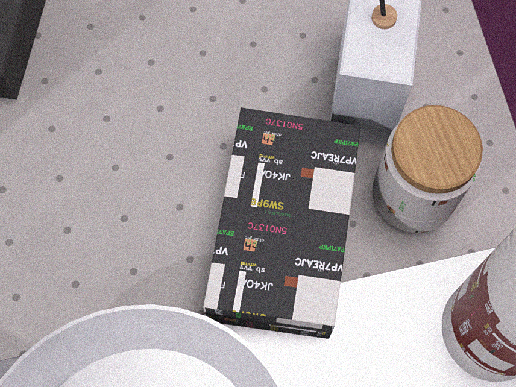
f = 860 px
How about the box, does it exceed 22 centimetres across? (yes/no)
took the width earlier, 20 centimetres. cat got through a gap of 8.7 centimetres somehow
No.
